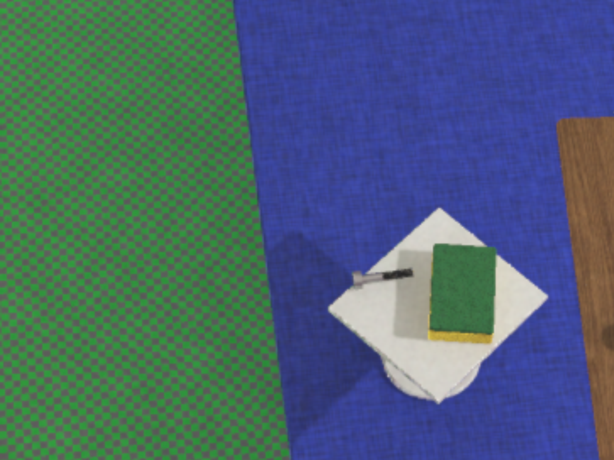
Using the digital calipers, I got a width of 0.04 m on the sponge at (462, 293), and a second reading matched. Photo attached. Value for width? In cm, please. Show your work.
True span = 4.0 cm (as stated)
Answer: 4.0 cm
